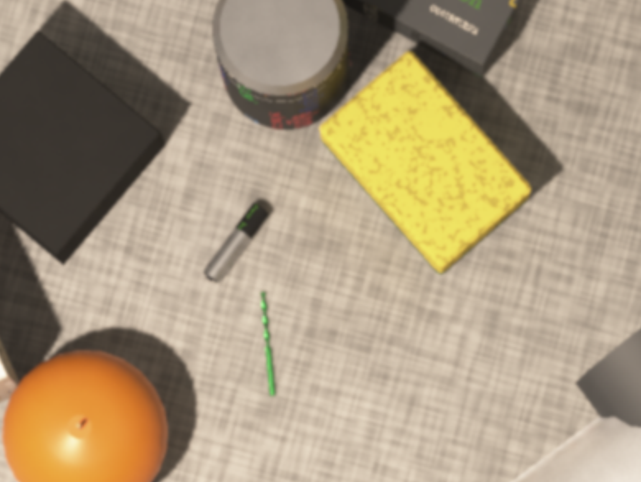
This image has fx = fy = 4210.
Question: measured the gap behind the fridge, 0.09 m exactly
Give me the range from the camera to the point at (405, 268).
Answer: 2.14 m

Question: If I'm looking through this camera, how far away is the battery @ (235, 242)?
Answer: 2.13 m

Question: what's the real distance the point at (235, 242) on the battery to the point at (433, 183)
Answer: 0.11 m

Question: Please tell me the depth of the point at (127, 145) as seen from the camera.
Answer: 2.1 m

